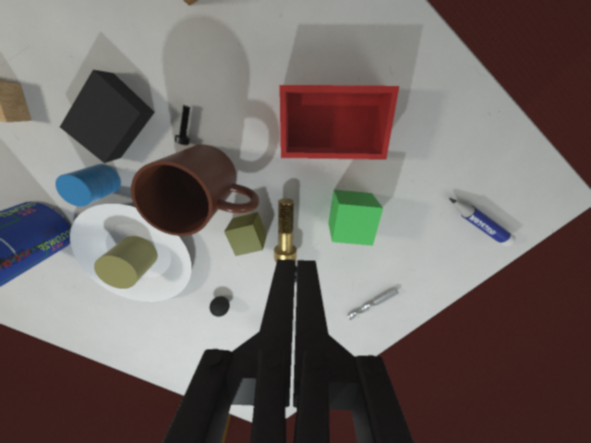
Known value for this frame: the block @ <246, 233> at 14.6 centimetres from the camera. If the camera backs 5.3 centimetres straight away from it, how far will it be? 19.9 centimetres.
